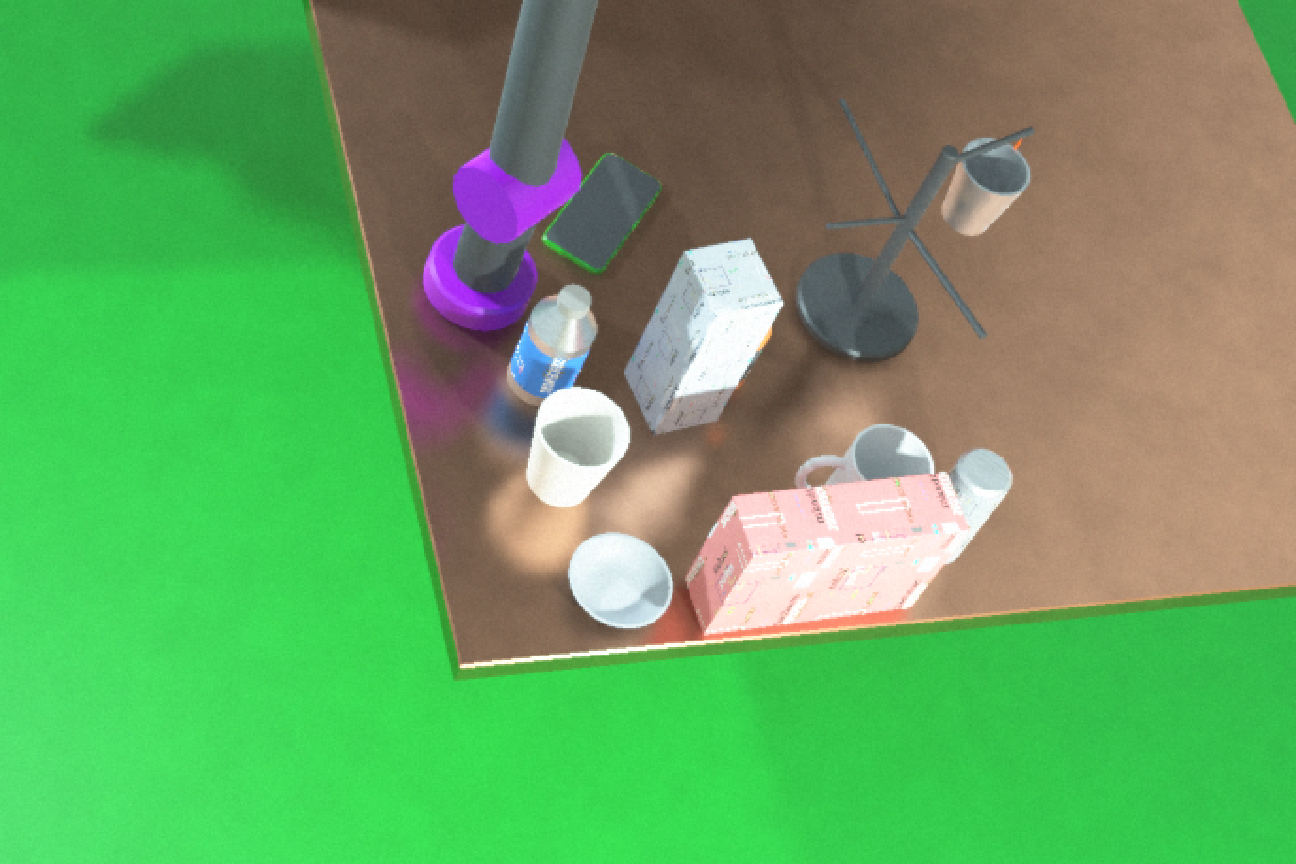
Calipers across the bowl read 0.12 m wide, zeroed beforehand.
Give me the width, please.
0.12 m
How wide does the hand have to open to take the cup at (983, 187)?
0.08 m
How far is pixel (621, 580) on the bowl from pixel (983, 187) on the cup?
0.63 m
